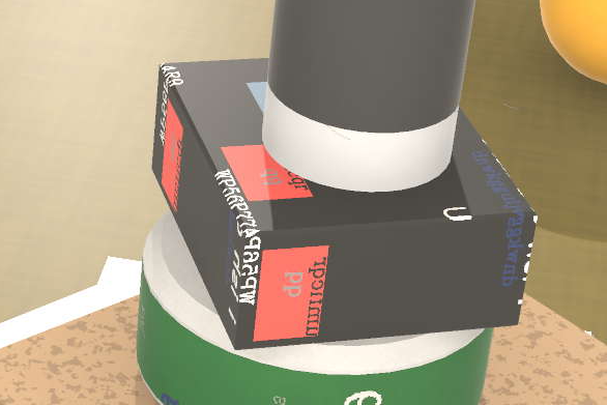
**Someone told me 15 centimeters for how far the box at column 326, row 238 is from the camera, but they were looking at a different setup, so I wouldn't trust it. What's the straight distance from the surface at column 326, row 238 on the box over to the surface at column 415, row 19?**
5.1 centimeters

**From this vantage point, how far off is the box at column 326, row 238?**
47.5 centimeters

